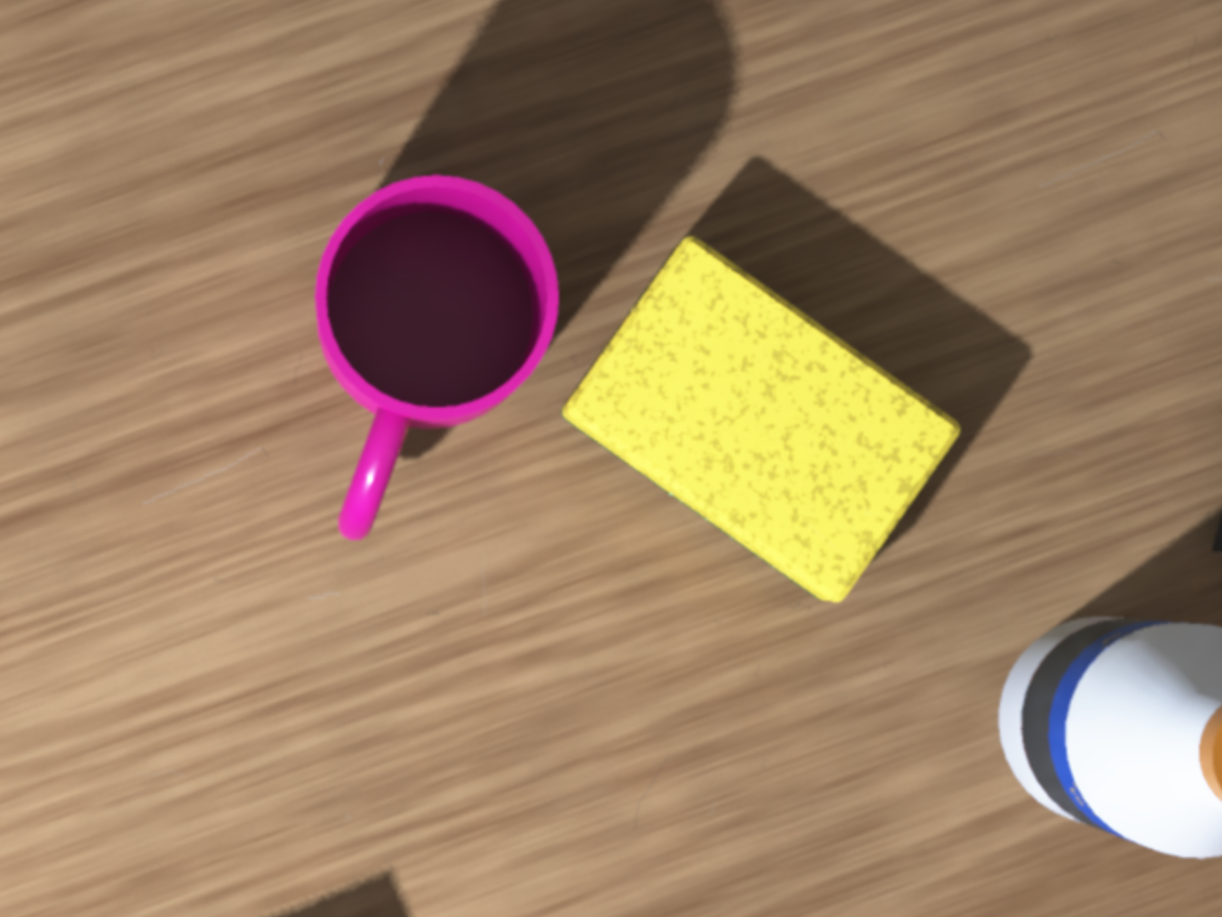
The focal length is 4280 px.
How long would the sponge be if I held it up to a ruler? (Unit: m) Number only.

0.096

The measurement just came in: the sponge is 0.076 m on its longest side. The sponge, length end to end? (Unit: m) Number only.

0.076

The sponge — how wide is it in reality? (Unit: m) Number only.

0.051

